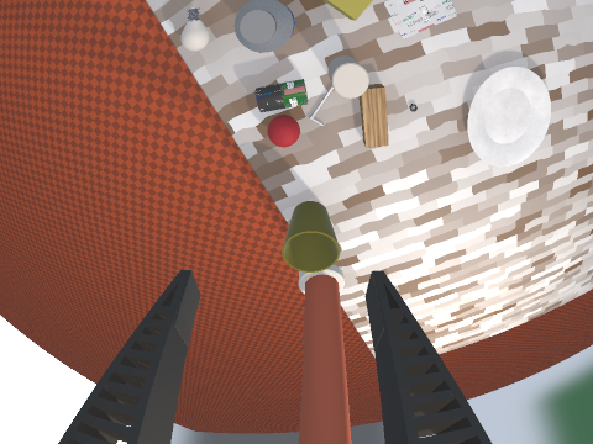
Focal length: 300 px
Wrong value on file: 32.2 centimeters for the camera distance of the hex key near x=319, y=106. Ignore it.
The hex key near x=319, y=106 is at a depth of 37.6 centimeters.
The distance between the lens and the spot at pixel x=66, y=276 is 168.1 centimeters.
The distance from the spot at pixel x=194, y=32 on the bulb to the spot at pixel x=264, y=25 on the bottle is 13.3 centimeters.
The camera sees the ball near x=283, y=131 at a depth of 36.2 centimeters.
